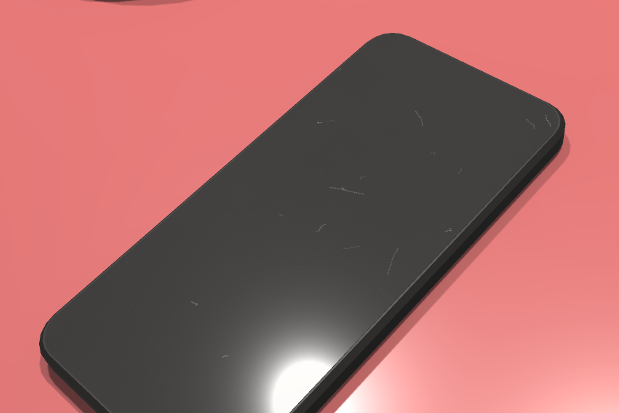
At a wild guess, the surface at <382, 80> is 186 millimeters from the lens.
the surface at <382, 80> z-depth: 261 millimeters
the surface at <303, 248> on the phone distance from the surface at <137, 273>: 44 millimeters
